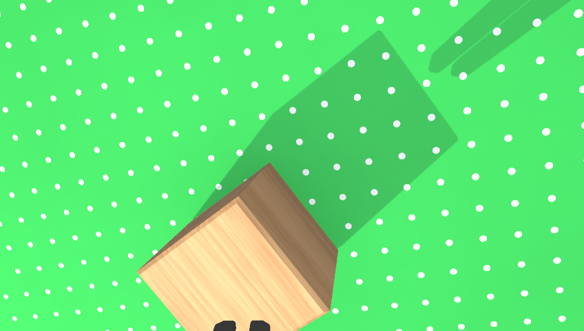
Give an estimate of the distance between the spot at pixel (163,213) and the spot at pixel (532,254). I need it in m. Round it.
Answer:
~0.15 m.
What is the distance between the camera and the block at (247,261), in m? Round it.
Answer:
~0.12 m.
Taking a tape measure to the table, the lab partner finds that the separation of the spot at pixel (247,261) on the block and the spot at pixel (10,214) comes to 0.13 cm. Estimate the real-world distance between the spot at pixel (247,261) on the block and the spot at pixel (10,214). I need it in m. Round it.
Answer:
About 0.13 m, going by the photo. Is 0.13 cm a typo?
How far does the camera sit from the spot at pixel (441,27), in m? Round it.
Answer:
~0.14 m.
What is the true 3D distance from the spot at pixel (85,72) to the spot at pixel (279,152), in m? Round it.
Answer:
~0.09 m.
